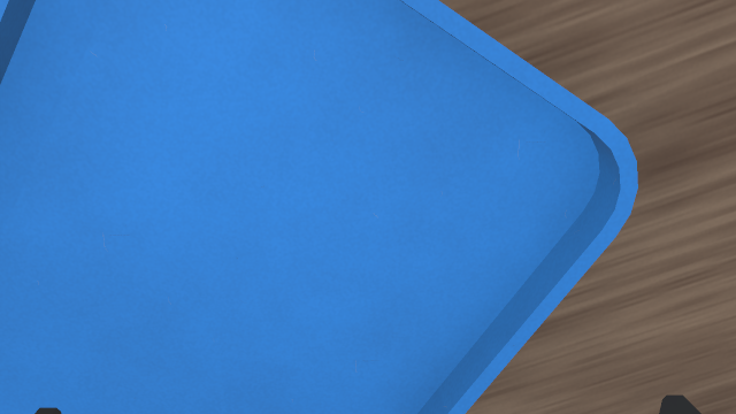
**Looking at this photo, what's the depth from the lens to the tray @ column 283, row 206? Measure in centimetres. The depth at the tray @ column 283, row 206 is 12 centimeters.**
12 centimeters

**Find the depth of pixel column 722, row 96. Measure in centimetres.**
11.9 centimeters

